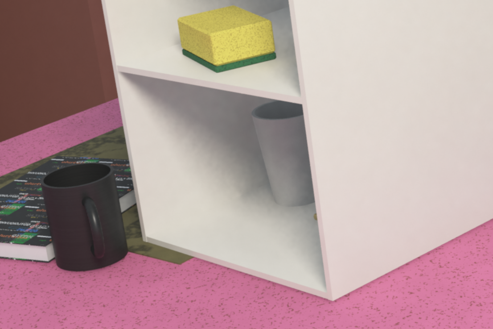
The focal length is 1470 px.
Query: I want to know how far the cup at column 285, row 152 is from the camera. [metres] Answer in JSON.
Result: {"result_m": 1.44}
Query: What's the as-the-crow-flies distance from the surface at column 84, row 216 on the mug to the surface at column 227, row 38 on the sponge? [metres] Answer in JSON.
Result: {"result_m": 0.22}
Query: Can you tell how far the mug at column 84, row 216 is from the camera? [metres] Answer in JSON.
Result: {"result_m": 1.38}
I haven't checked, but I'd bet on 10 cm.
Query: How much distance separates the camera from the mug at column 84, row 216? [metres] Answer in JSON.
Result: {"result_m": 1.38}
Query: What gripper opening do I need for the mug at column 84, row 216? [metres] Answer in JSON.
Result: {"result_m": 0.07}
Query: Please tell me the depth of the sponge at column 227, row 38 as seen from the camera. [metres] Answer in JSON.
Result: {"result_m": 1.3}
